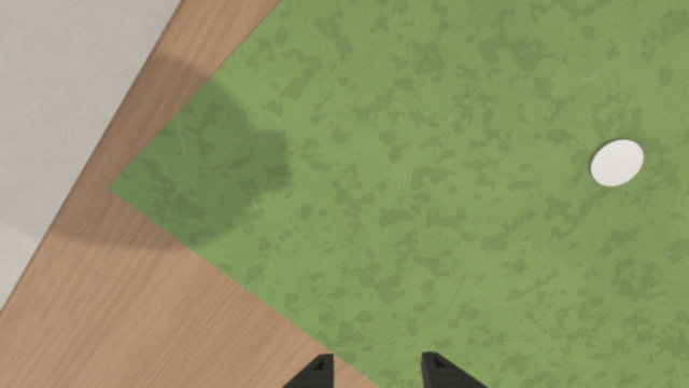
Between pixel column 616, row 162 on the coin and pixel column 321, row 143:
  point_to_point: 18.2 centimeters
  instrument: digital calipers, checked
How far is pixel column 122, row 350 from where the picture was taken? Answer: 39.1 centimeters
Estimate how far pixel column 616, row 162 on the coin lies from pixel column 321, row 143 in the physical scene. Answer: 18.2 centimeters
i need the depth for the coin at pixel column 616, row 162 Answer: 32.5 centimeters
